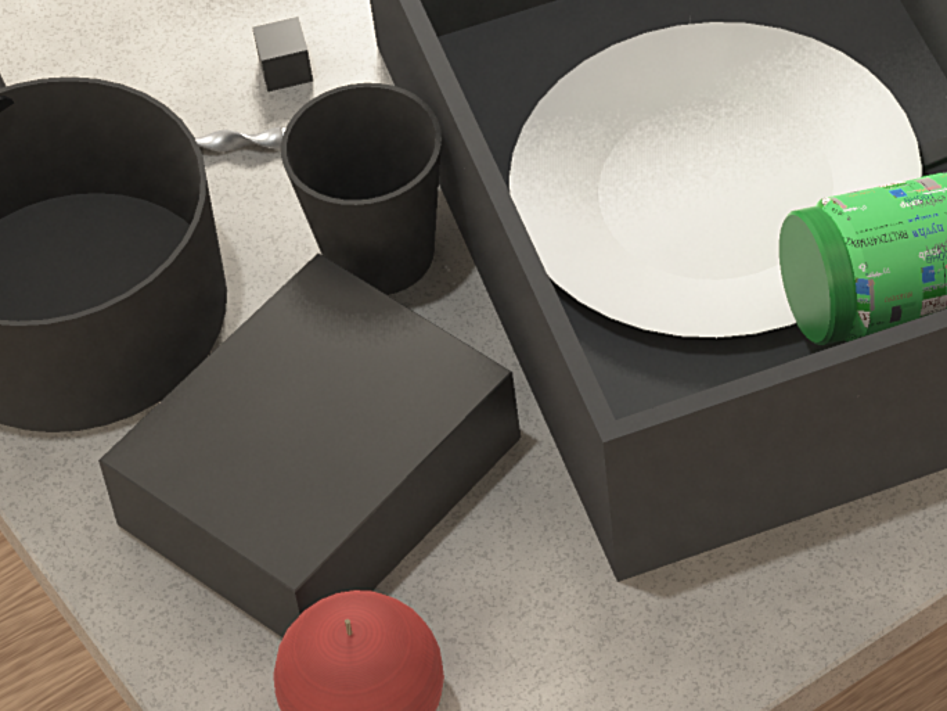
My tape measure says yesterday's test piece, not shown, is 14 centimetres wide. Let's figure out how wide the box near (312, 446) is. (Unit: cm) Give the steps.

Depth ~ 177.4 cm
Edges: (188, 573), (436, 325)
Apparent span = sqrt((436 - 188)**2 + (573 - 325)**2) = 351 px
Focal length ~ 3470 px
Real span = depth * apparent span / focal length = 177.4 * 351 / 3470 = 17.9 cm
